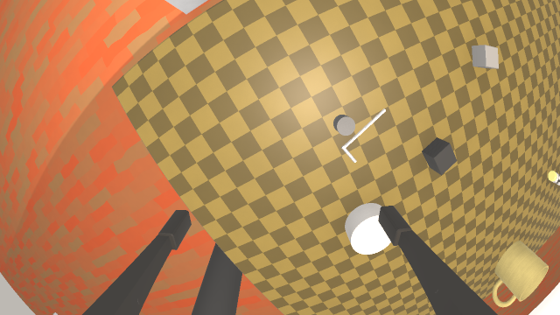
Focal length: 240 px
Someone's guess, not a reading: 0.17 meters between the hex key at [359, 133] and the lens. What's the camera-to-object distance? 0.199 meters
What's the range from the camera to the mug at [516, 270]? 0.225 meters
